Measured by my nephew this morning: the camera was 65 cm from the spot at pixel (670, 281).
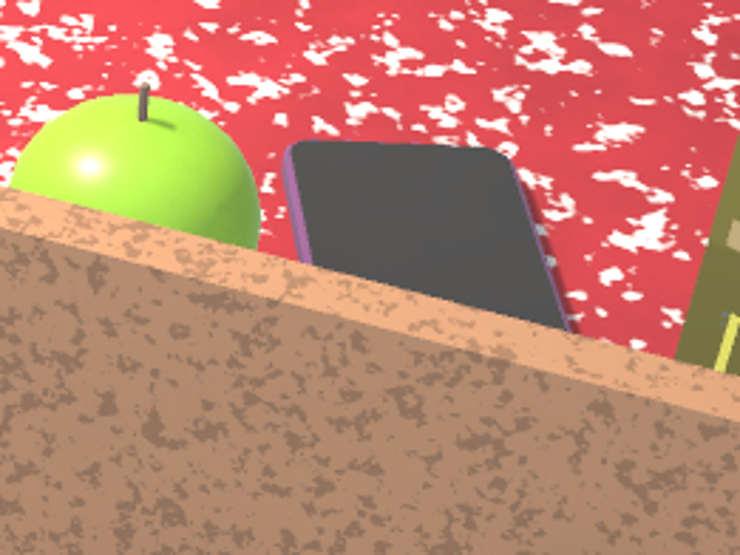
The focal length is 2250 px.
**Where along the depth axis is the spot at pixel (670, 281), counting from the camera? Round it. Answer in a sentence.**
That's 65 cm.

